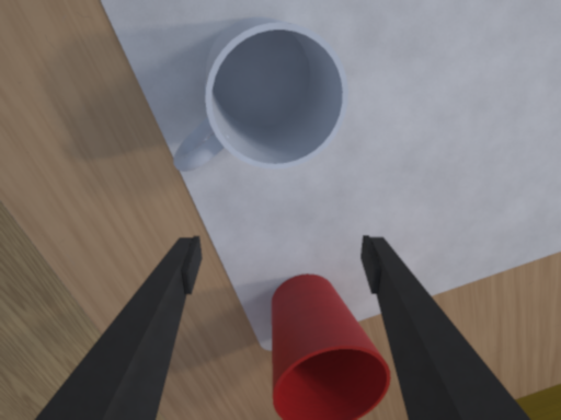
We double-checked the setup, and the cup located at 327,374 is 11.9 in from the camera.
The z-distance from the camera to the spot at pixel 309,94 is 9.6 in.
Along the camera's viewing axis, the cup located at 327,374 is 11.9 in out.
